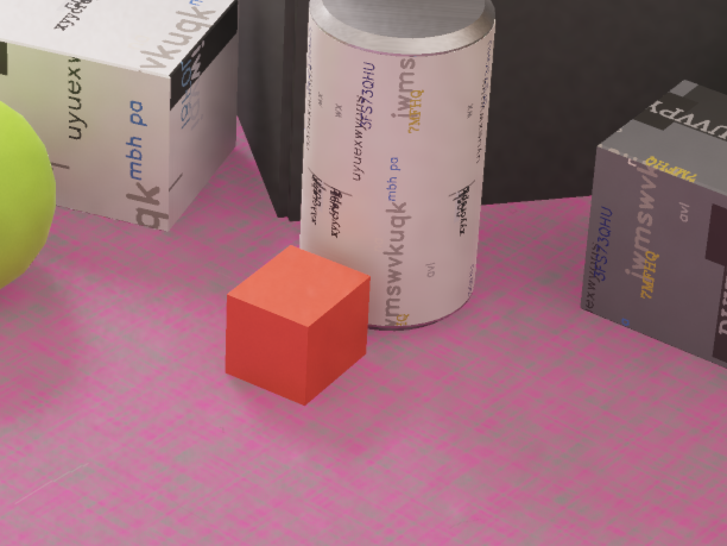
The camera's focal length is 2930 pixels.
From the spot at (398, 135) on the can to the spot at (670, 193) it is 10.1 cm.
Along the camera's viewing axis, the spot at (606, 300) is 108.8 cm out.
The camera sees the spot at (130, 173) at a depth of 112 cm.
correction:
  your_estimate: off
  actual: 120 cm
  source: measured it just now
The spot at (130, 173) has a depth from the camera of 120 cm.
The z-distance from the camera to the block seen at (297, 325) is 109.4 cm.
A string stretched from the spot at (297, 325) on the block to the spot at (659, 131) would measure 16.7 cm.
